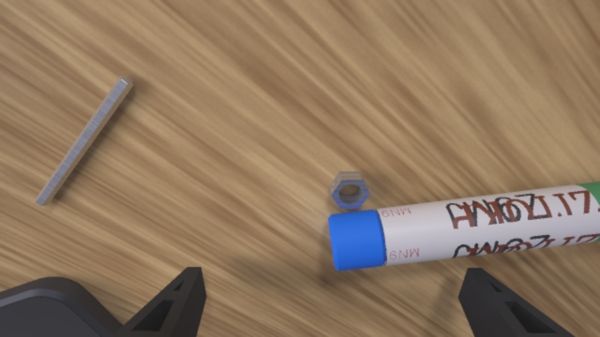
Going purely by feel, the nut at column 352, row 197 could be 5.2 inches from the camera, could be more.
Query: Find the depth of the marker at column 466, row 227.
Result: about 3.5 inches
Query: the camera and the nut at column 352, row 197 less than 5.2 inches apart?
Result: yep
